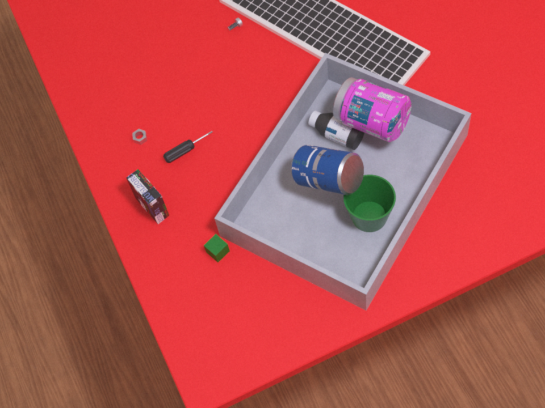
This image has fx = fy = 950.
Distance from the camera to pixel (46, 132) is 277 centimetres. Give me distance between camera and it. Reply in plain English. 277 centimetres from the camera.
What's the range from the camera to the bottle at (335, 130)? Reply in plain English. The depth is 176 centimetres.
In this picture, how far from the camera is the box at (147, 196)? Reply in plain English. 169 centimetres.
